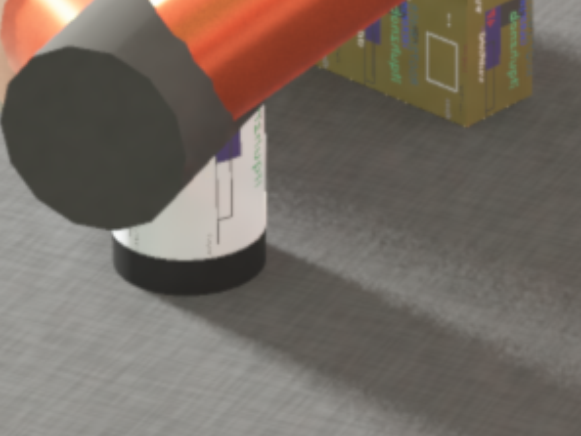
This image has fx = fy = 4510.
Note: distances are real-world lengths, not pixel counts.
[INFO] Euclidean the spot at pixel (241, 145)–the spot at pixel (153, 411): 0.11m.
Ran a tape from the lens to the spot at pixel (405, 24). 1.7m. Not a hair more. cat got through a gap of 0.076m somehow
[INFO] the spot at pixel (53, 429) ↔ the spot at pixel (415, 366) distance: 0.13m.
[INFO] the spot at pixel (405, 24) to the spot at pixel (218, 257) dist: 0.16m.
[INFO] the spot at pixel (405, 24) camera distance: 1.7m.
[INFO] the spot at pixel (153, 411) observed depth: 1.52m.
